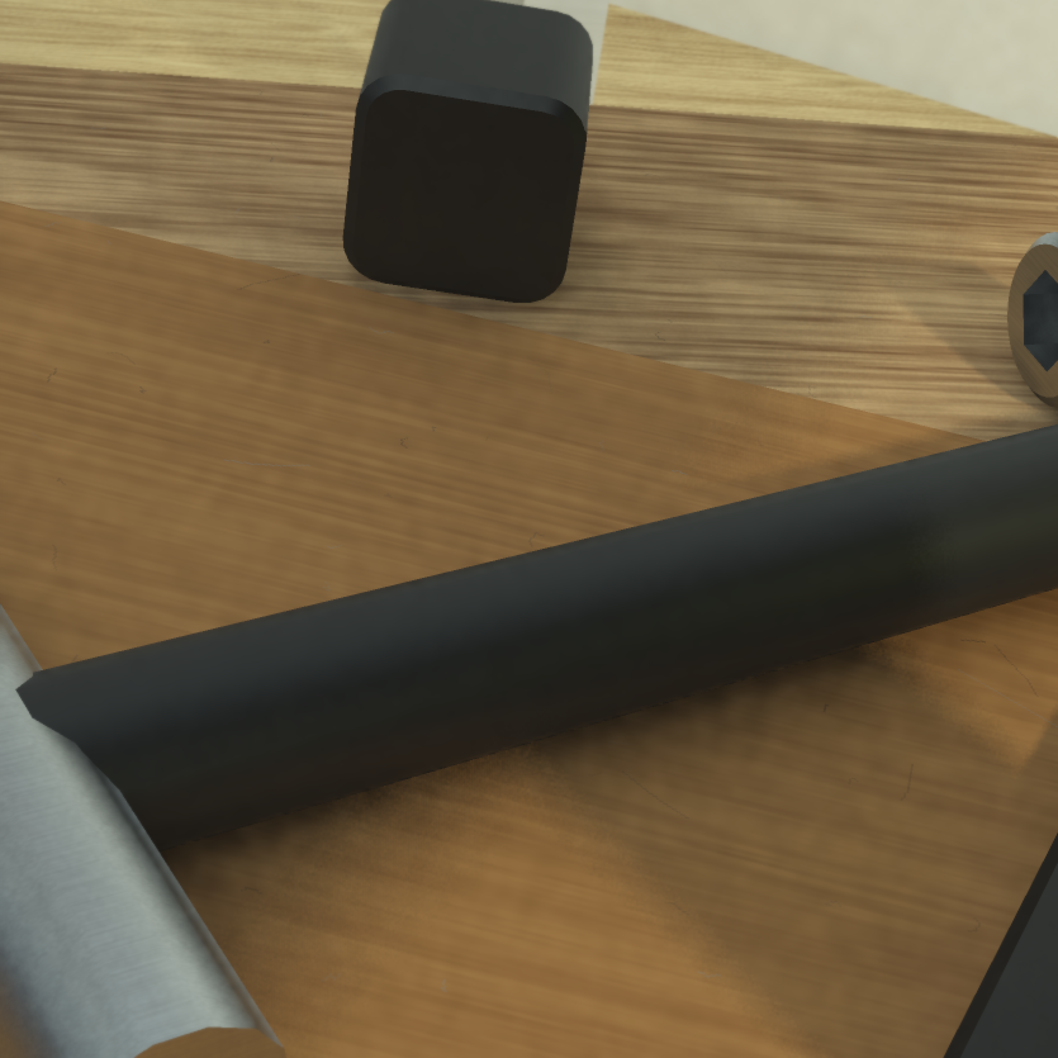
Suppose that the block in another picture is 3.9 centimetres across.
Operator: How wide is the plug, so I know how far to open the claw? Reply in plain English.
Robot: The width across the plug works out to 3.9 centimetres.
